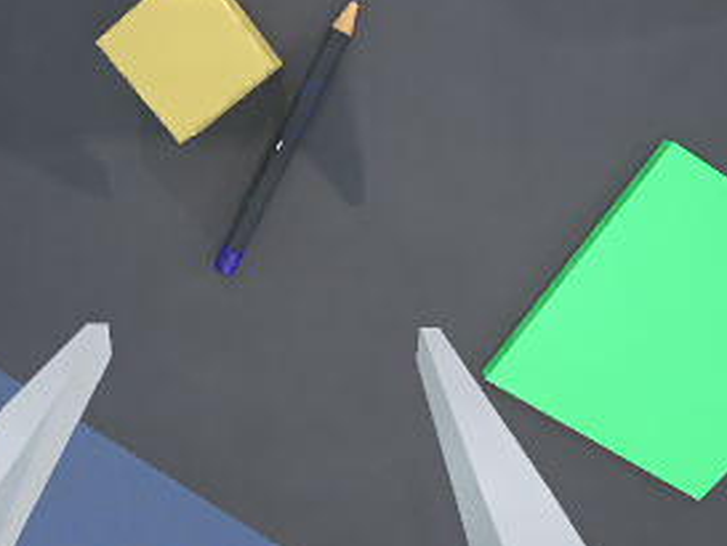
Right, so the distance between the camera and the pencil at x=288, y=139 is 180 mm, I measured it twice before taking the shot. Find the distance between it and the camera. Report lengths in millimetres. 180 mm
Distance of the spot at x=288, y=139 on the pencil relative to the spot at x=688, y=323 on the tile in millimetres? around 147 mm
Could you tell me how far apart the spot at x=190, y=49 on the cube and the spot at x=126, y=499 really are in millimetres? around 1259 mm
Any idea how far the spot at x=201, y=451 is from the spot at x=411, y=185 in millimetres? around 128 mm
